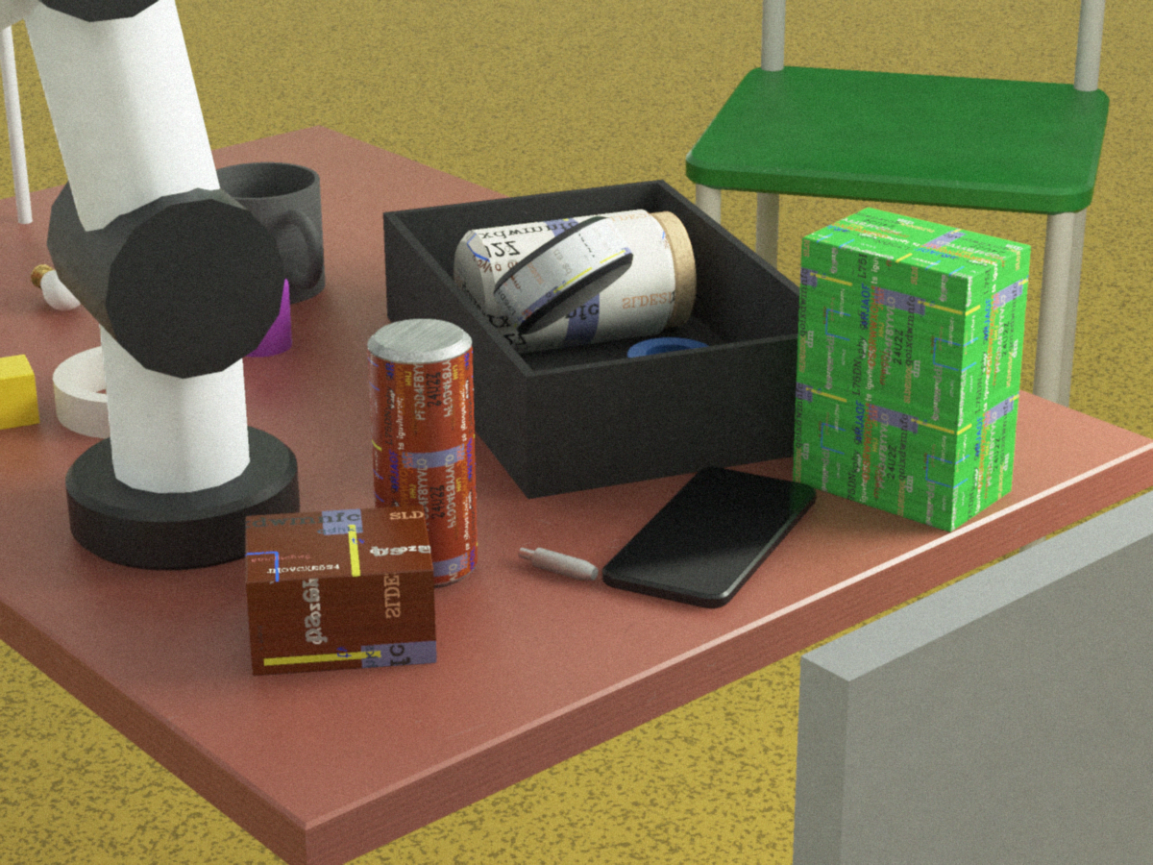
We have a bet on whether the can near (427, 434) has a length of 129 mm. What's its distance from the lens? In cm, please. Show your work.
Real span ≈ 11.2 cm
Edges: (418, 319), (428, 536)
Apparent span = √((428 − 418)² + (536 − 319)²) = 217 px
Focal length ≈ 2290 px
Depth = focal length × real span / apparent span = 2290 × 11.2 / 217 = 118.2 cm
